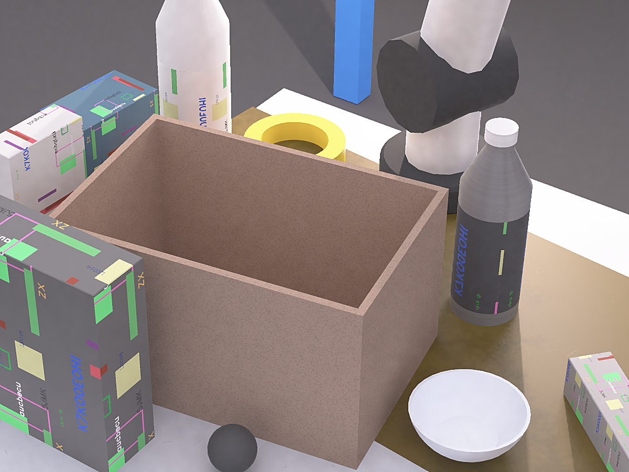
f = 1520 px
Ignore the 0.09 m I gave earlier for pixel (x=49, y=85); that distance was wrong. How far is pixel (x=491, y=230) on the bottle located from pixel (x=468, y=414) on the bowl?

0.17 m

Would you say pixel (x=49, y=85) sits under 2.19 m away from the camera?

No

